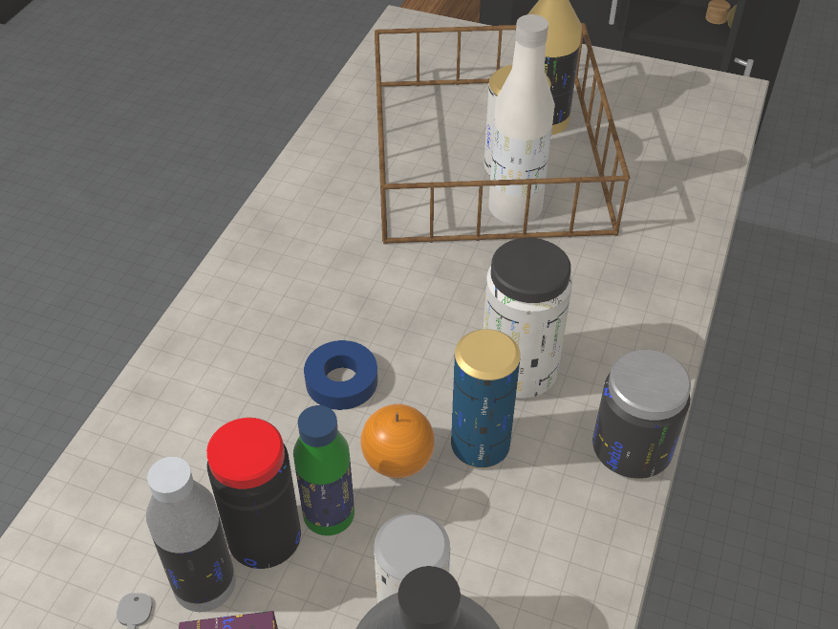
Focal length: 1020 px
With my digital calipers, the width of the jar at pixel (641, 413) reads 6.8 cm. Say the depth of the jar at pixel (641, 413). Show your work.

Physical span = 6.8 cm (your figure)
Edge pixels: (601, 400), (681, 427)
Span in the image = sqrt((681 - 601)**2 + (427 - 400)**2) = 84 px
Depth = focal length * physical span / span in the image = 1020 * 6.8 / 84 = 82.6 cm
